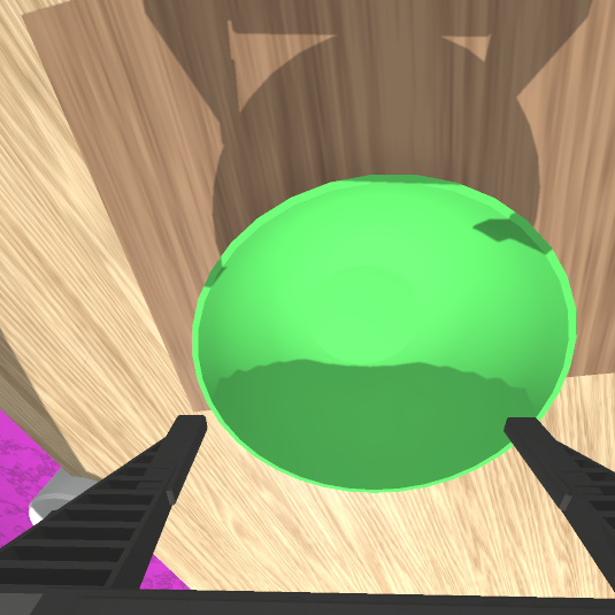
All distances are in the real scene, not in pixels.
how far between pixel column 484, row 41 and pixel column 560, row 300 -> roughly 12.3 cm
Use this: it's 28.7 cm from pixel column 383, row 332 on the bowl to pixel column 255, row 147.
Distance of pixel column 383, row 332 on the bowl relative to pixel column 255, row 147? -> 28.7 cm
